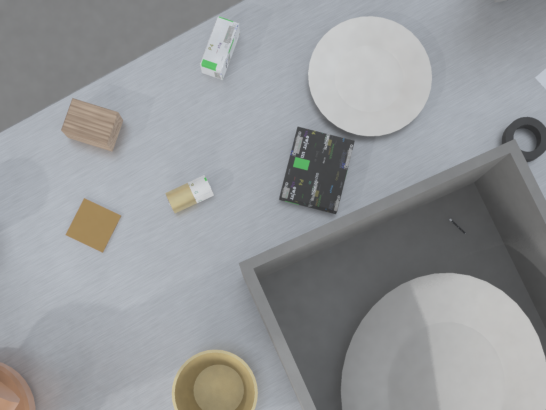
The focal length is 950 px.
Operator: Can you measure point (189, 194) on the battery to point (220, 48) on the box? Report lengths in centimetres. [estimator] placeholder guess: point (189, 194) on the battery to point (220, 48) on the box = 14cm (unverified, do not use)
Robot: 17.1cm.
